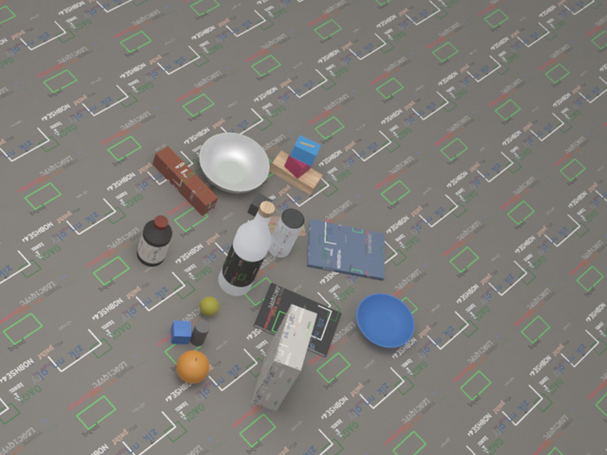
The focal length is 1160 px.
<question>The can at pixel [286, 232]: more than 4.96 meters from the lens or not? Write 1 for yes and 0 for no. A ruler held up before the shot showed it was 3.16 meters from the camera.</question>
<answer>0</answer>
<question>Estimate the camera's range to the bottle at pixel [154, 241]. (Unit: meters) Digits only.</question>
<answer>3.04</answer>
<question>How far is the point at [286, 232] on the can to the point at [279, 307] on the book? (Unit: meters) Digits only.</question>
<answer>0.2</answer>
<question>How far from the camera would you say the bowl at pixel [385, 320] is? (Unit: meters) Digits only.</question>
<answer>3.25</answer>
